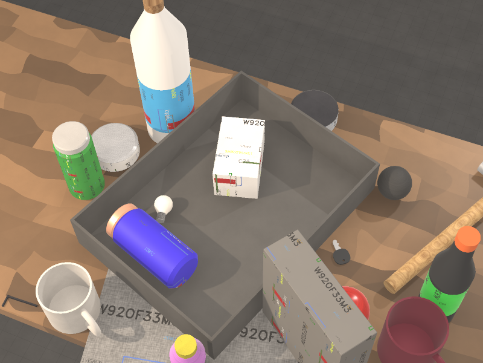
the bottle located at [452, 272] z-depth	1065 millimetres
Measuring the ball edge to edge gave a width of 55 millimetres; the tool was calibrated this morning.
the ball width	55 millimetres
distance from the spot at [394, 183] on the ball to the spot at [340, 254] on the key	145 millimetres
